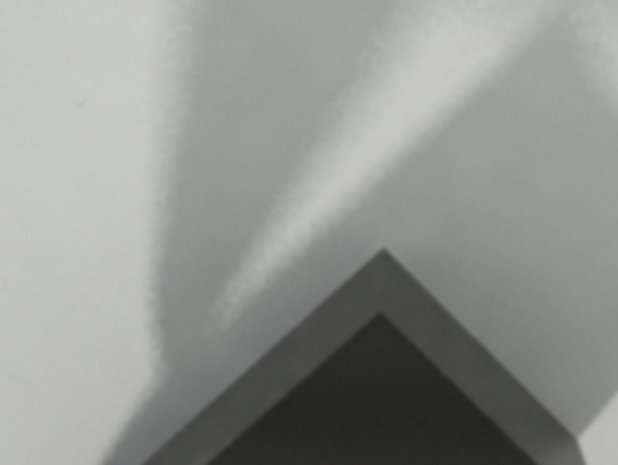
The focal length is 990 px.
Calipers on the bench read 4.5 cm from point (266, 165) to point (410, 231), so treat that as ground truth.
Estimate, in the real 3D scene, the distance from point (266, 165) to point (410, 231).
4.5 cm

